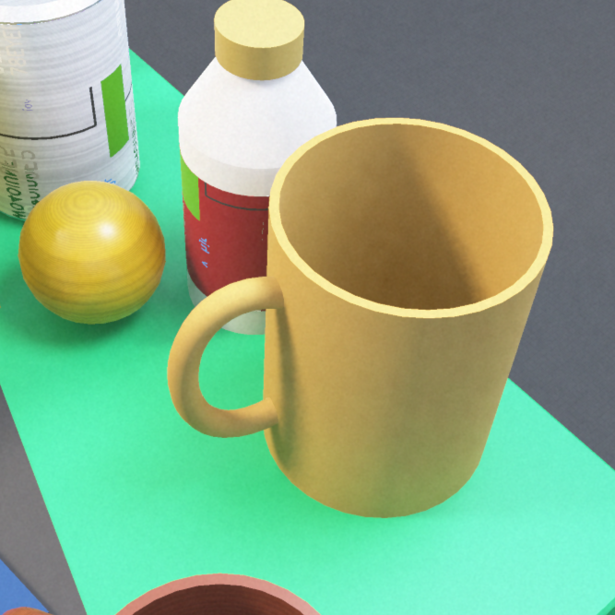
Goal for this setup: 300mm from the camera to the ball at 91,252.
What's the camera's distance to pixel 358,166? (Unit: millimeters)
About 356mm from the camera.
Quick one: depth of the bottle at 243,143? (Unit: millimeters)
Looks like 358mm.
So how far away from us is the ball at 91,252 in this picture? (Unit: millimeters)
Roughly 388mm.
